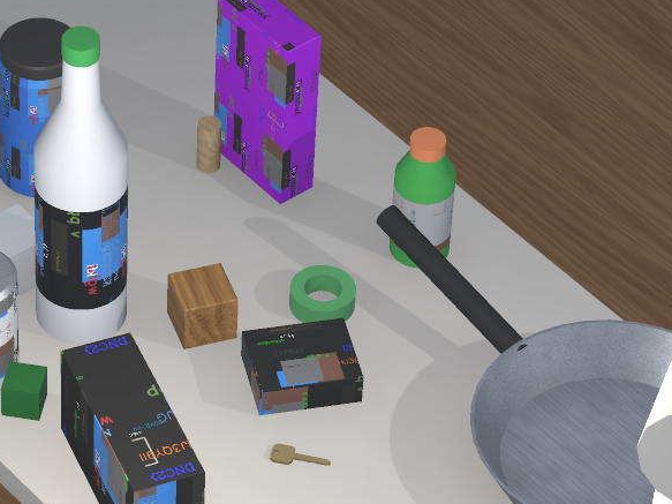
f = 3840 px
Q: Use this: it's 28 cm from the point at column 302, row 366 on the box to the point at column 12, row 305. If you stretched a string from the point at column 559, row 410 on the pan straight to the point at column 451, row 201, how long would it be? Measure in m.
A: It comes to 0.24 m.
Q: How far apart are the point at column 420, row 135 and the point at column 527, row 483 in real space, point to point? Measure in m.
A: I get 0.36 m.
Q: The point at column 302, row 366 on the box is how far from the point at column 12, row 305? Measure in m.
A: It's 0.28 m.
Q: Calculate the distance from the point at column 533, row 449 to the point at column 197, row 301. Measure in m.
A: It comes to 0.35 m.
